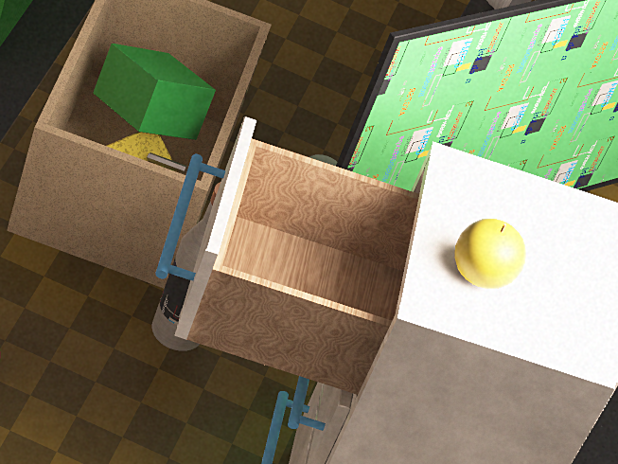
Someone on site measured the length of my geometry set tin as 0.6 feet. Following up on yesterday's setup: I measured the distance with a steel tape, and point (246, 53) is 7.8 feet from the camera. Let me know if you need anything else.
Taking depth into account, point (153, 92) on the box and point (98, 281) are 0.6 feet apart.
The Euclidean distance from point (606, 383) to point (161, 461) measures 1.7 feet.
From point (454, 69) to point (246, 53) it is 1.2 feet.
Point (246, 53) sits 7.8 feet from the camera.
